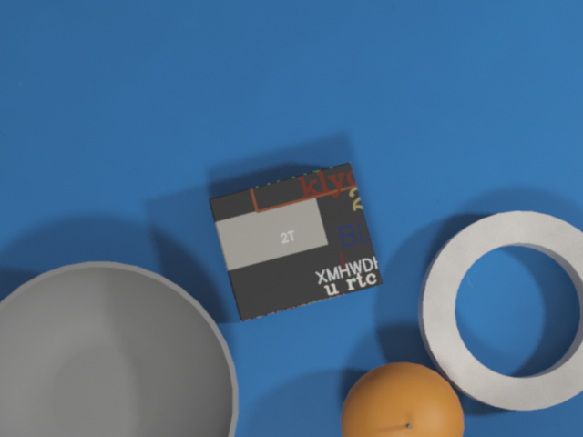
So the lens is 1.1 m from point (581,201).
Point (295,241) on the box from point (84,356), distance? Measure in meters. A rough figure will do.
0.16 m
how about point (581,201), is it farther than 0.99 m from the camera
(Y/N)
Y
